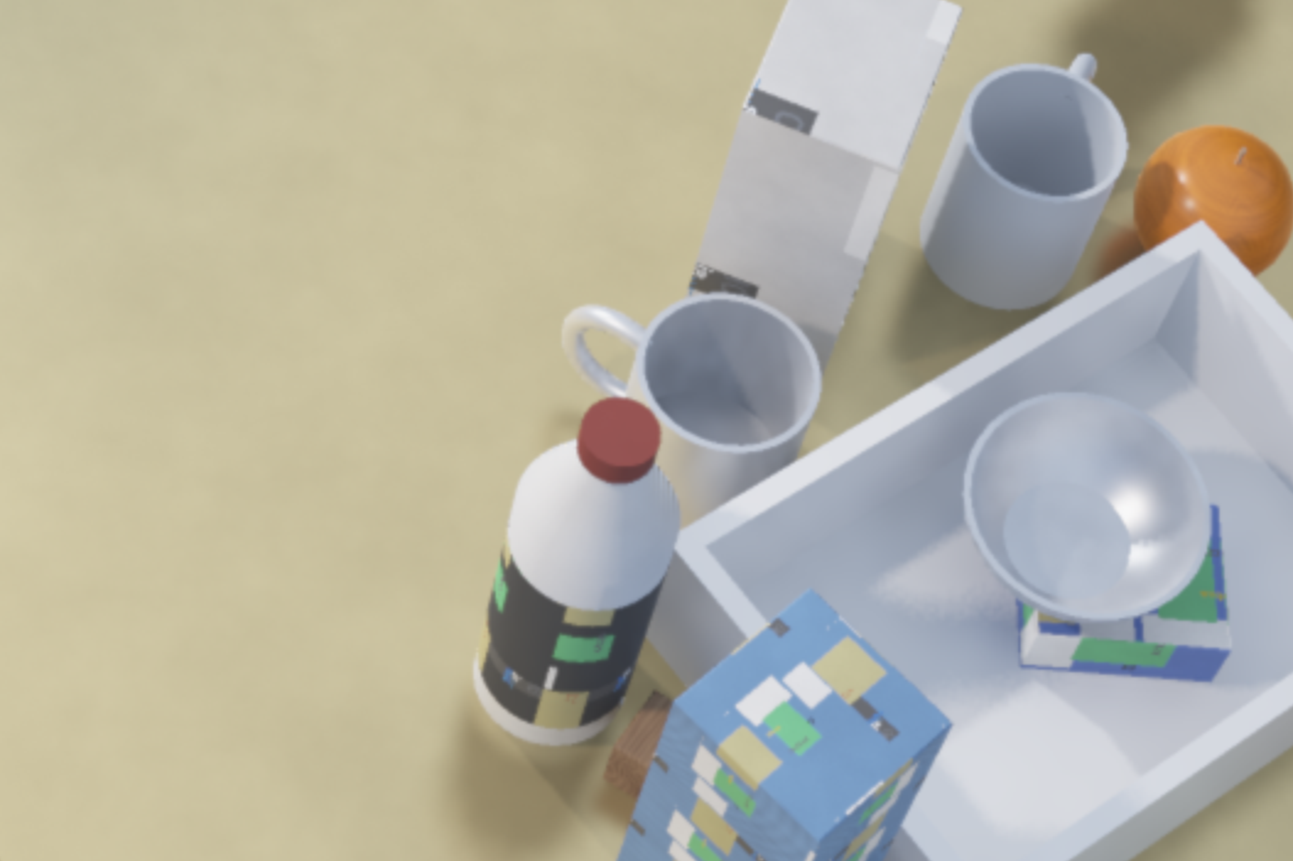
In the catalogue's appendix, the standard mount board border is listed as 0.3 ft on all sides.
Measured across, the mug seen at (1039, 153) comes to 0.2 ft.
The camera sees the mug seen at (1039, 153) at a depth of 5.2 ft.
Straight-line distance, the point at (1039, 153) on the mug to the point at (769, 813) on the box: 1.5 ft.
